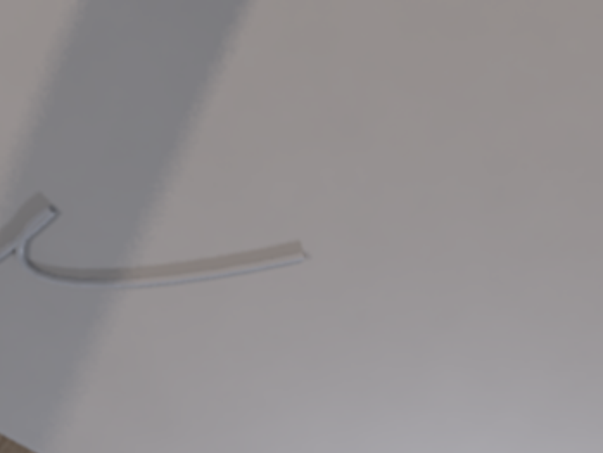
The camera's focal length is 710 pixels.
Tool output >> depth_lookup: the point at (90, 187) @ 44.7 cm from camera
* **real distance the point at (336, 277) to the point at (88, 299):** 17.3 cm
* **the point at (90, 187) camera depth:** 44.7 cm
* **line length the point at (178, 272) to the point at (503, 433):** 28.6 cm
